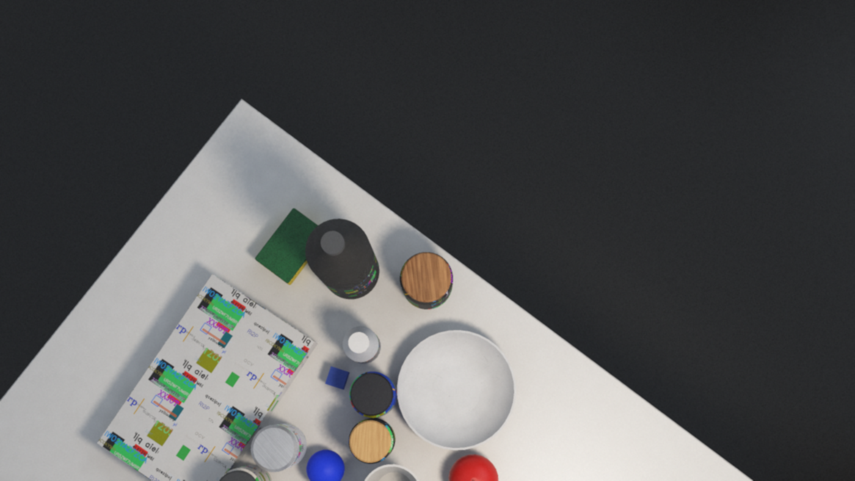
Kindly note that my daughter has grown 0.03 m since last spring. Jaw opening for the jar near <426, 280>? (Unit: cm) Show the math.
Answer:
Depth ≈ 165.5 cm
Opposite edges: (400, 280), (452, 280)
Apparent span = 452 − 400 = 52 px
Focal length ≈ 1140 px
True span = depth × apparent span / focal length = 165.5 × 52 / 1140 = 7.5 cm
